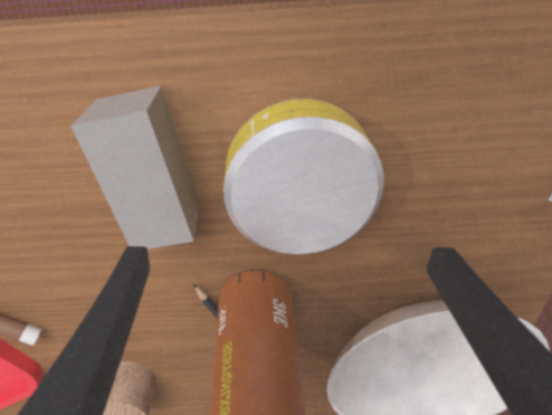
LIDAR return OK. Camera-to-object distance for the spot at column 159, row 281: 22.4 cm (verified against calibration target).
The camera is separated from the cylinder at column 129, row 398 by 24.5 cm.
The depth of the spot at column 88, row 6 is 67.2 cm.
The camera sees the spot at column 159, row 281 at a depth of 22.4 cm.
